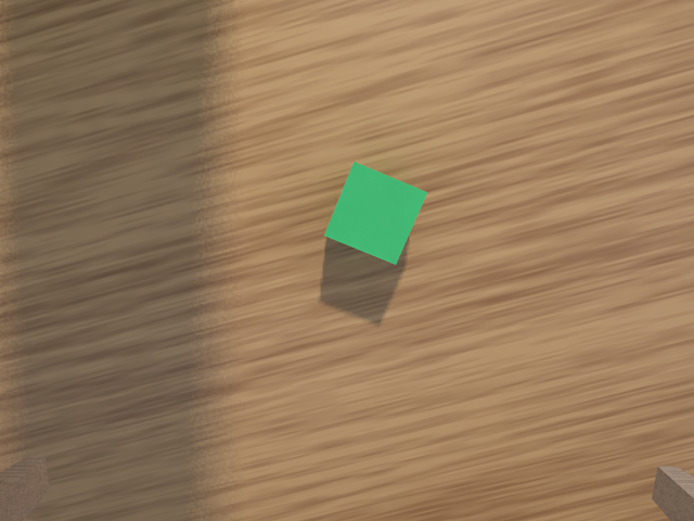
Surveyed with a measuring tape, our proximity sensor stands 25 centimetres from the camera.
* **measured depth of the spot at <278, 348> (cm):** 20
